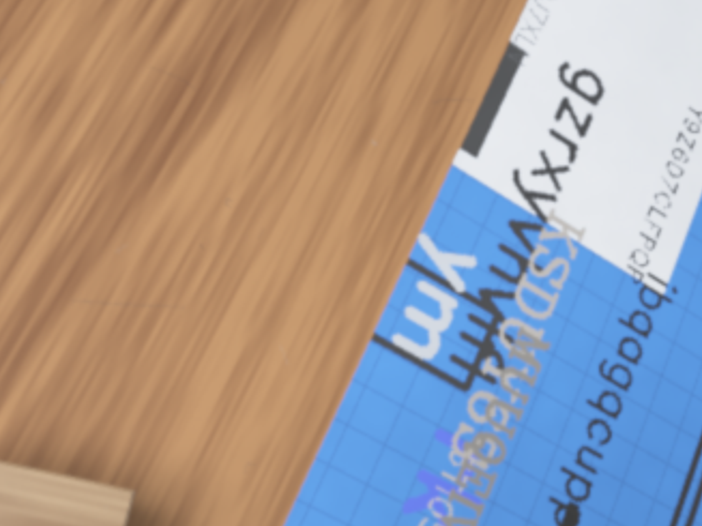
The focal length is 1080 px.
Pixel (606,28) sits 37 cm from the camera.
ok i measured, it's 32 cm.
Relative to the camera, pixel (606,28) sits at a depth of 32 cm.
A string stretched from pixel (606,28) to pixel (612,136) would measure 3 cm.
